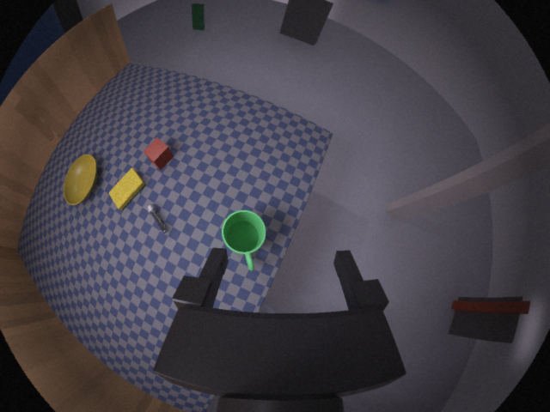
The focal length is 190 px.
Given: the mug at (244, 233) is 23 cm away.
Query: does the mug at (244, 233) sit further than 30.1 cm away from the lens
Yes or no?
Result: No
